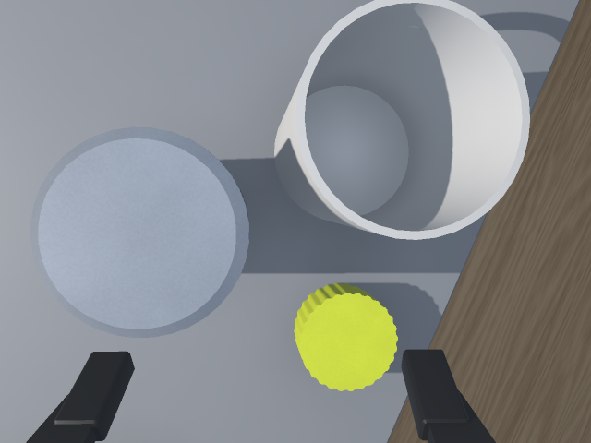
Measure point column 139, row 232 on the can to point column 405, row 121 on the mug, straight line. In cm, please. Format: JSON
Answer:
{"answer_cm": 17.7}
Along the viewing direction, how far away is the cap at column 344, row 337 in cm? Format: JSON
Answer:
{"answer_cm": 23.7}
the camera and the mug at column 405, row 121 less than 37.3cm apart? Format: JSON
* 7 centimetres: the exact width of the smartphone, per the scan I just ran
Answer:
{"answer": true}
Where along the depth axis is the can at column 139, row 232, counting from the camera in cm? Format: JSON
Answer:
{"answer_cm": 13}
